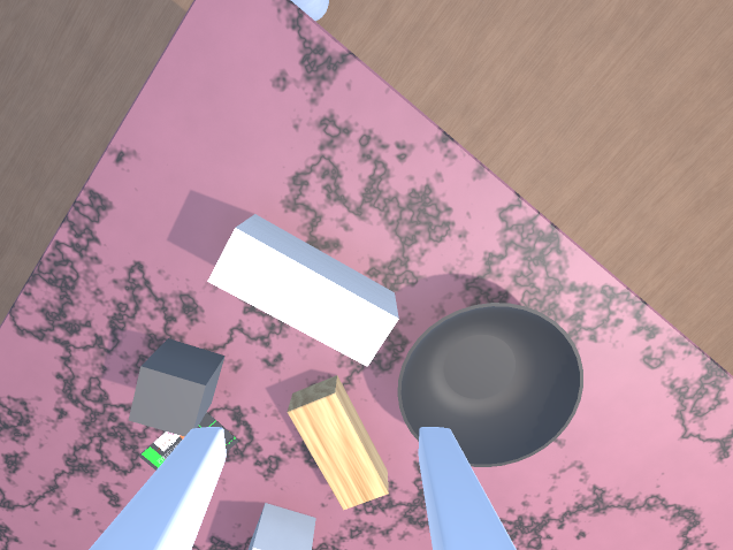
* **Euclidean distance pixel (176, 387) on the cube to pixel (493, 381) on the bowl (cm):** 27.3
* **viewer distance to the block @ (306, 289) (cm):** 33.7
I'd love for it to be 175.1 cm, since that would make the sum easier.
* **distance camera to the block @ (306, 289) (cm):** 33.7
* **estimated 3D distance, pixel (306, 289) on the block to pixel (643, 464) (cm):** 37.8
